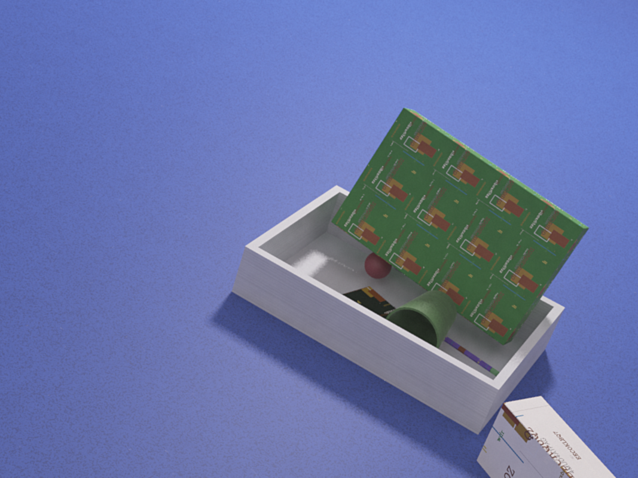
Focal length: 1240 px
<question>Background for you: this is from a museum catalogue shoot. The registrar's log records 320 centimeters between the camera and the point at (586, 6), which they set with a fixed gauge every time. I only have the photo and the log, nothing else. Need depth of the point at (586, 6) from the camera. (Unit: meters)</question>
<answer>3.2 m.</answer>
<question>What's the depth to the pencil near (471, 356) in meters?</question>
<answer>1.7 m.</answer>
